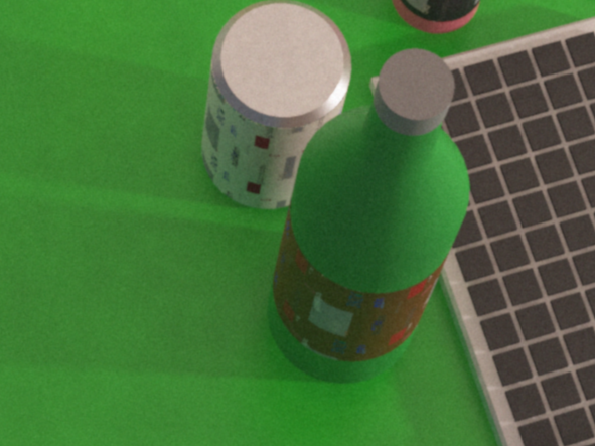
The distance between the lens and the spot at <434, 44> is 128.7cm.
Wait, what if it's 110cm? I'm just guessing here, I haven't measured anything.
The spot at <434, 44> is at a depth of 128.7cm.
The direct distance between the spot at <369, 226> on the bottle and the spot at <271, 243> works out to 22cm.
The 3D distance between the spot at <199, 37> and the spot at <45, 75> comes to 8.3cm.
